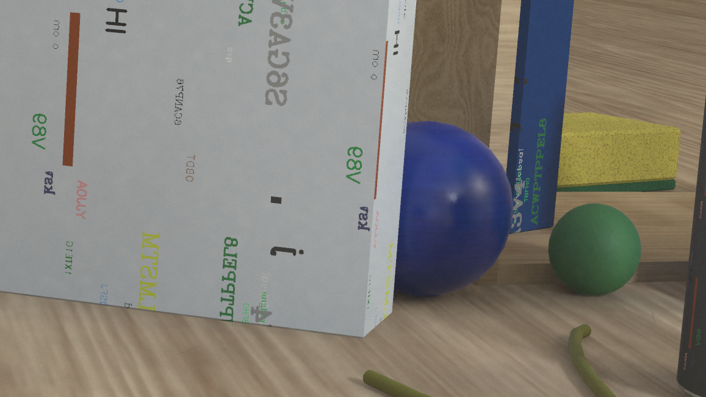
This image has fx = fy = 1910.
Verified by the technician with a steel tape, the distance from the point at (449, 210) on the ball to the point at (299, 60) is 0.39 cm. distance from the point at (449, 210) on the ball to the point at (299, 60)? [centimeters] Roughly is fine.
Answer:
0.39 cm can't be right. It looks like about 10 cm.
